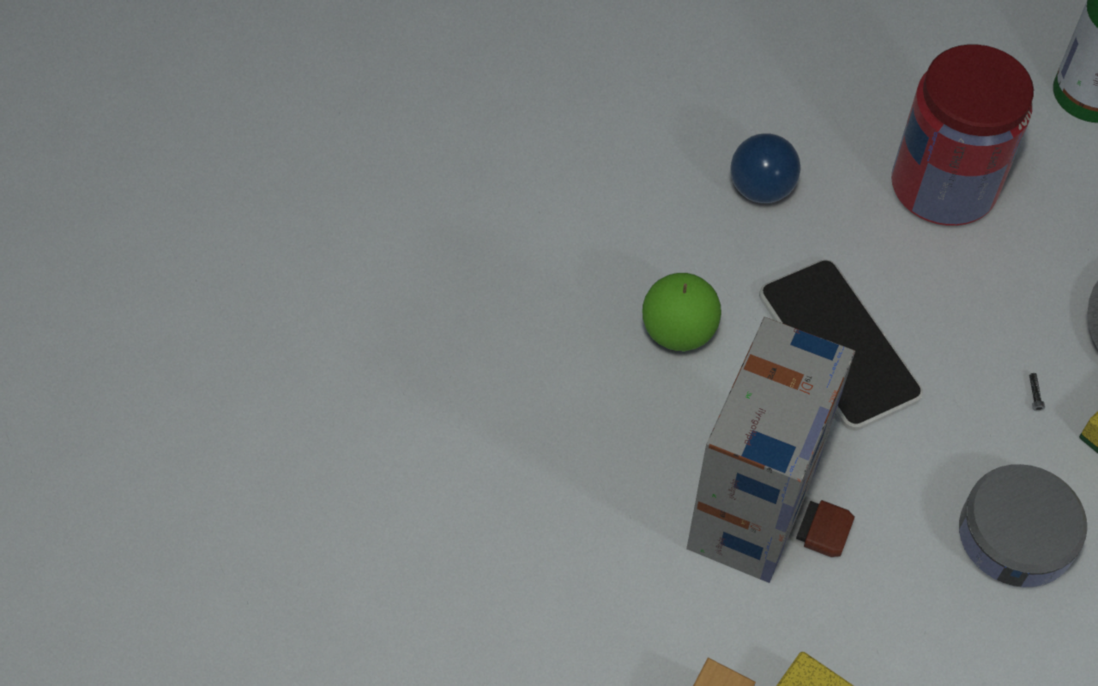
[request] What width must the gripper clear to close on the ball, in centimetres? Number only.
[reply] 5.6
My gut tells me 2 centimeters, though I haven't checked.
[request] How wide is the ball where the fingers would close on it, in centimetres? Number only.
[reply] 5.6
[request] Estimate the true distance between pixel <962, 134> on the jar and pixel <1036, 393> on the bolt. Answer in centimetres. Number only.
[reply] 20.5
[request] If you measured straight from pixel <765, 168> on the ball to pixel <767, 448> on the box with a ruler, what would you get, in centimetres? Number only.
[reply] 33.3
